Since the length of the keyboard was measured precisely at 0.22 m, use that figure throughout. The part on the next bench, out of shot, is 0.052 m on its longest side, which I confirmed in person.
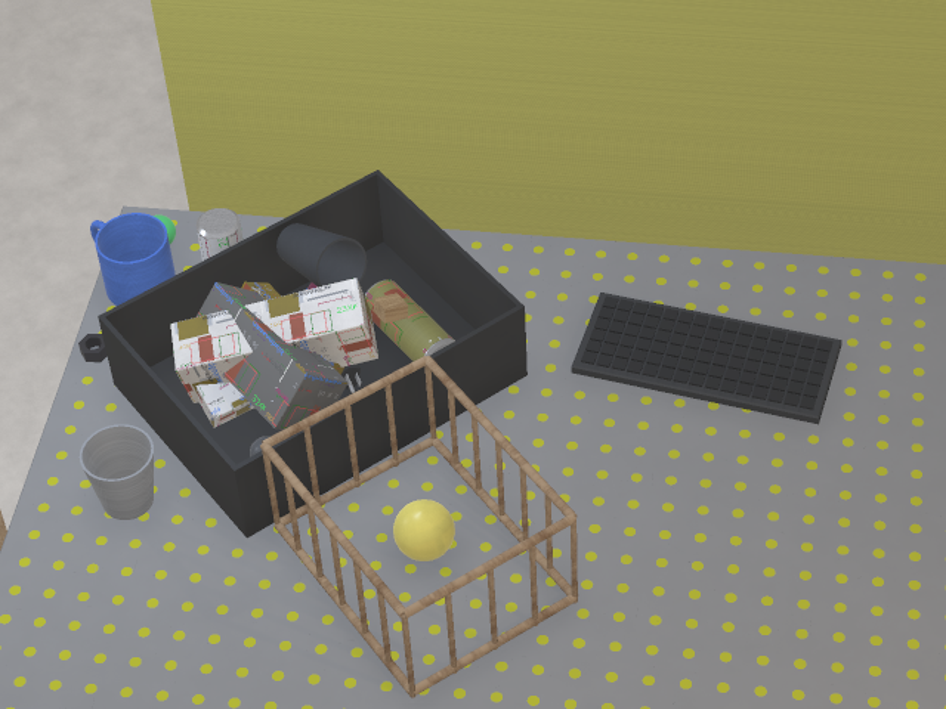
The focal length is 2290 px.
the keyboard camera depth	2.03 m
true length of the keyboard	0.22 m
